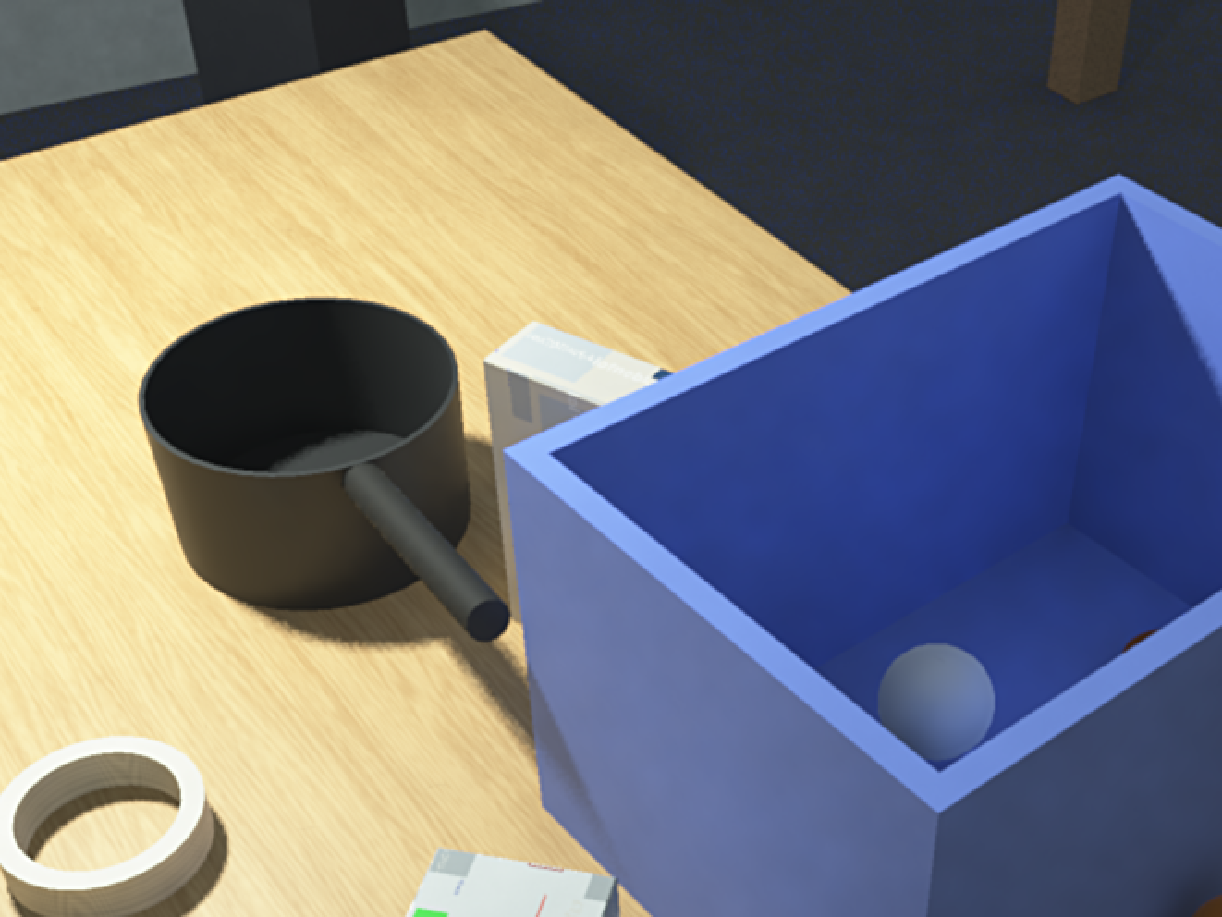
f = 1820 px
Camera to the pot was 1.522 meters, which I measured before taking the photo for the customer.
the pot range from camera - 1.522 meters
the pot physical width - 0.221 meters
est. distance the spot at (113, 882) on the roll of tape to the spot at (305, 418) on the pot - 0.513 meters
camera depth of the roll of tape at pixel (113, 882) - 1.141 meters
